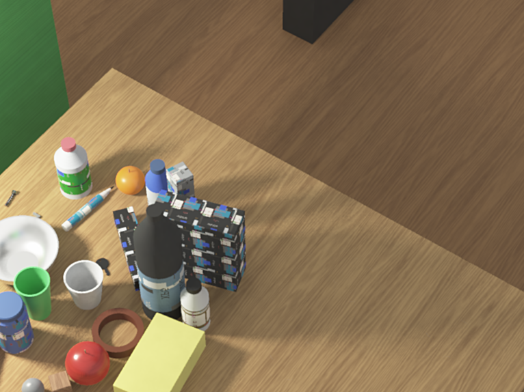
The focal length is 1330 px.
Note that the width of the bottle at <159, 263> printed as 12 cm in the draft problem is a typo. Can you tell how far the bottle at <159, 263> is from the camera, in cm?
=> 244
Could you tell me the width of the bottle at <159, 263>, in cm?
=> 8
